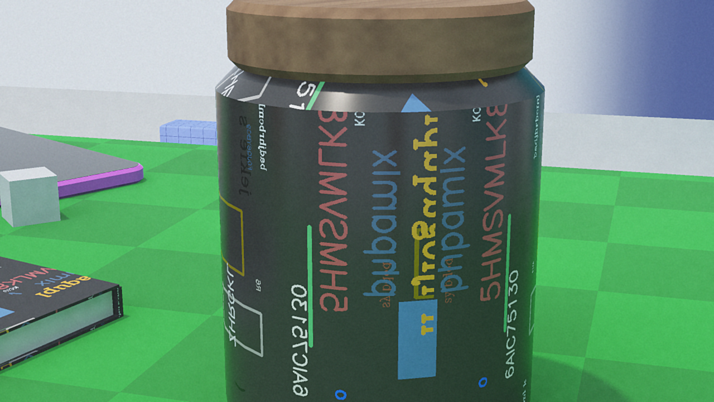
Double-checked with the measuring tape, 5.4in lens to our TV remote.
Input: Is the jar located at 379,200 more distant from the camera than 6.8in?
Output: Yes
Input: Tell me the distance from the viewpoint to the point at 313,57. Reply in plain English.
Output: It's about 8in away.
